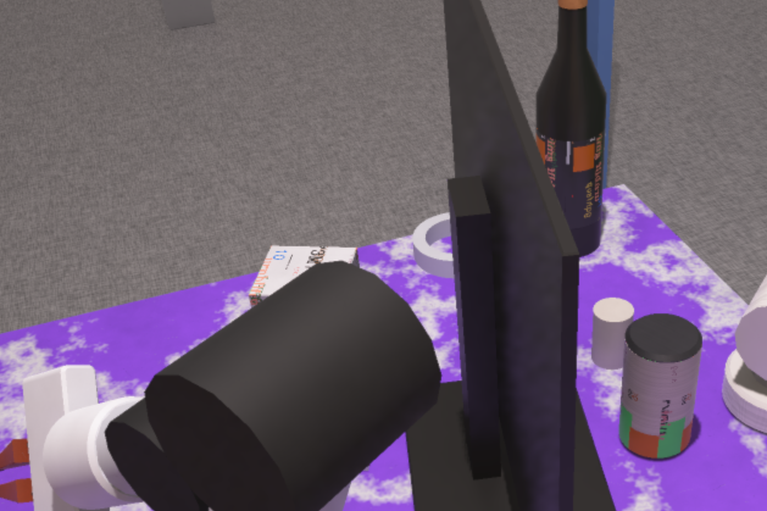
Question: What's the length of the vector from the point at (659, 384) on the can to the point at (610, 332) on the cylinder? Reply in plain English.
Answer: It's about 14 cm.

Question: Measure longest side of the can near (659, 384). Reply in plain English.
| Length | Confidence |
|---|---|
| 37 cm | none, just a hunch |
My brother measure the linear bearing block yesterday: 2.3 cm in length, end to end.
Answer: Roughly 13.2 cm at its longest.

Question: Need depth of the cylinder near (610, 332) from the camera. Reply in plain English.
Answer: Depth: 96.9 cm.

